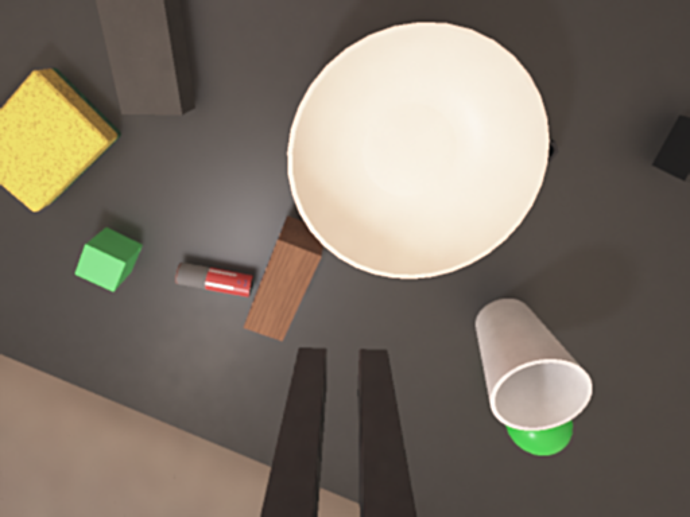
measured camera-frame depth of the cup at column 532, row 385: 40.6 centimetres
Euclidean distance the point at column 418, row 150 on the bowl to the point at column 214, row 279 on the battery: 21.9 centimetres
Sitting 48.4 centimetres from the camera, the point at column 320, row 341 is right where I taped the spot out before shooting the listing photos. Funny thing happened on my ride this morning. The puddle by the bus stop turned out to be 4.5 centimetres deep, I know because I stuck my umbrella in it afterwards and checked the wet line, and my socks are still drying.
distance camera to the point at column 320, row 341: 48.4 centimetres
